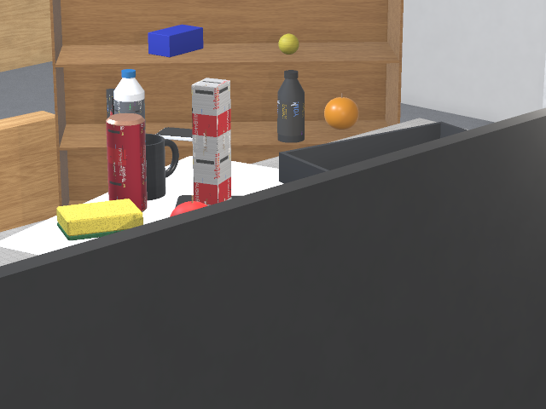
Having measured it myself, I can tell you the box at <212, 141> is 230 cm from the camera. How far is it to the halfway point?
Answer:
115 cm
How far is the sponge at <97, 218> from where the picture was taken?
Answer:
230 cm
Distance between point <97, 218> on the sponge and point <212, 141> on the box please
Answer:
21.5 cm
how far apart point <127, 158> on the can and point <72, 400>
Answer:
104.2 cm
